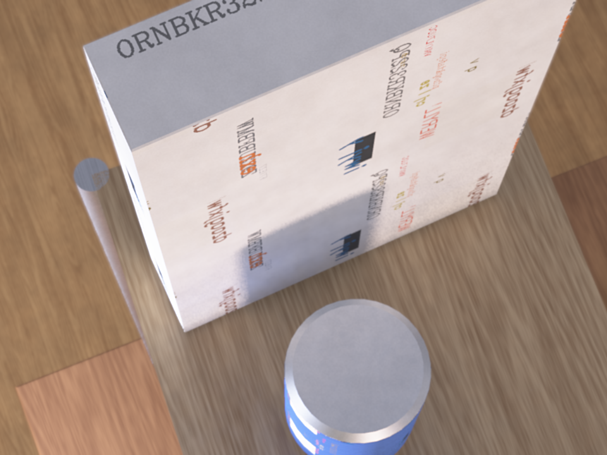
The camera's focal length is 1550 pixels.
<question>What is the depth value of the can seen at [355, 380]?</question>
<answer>~779 millimetres</answer>
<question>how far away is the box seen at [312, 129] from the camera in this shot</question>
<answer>~666 millimetres</answer>
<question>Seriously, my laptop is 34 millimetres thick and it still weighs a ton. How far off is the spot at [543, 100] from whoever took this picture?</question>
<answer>~2437 millimetres</answer>
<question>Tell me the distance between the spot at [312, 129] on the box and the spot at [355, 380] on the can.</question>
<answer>~165 millimetres</answer>
